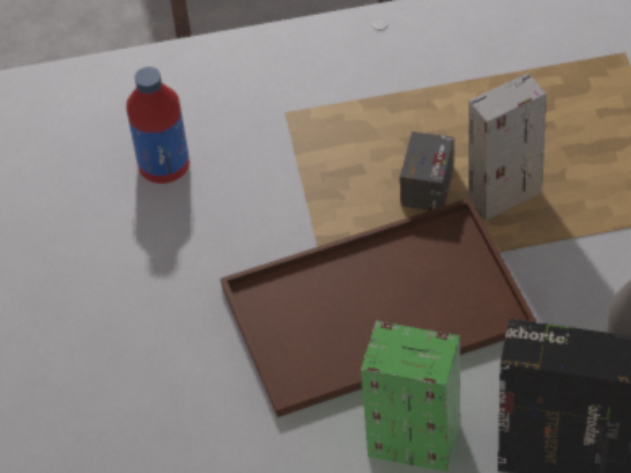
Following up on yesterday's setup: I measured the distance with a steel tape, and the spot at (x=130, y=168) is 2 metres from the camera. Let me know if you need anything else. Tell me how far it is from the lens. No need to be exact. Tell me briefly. 2 metres.
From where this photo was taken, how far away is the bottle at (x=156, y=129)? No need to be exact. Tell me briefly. 1.9 metres.
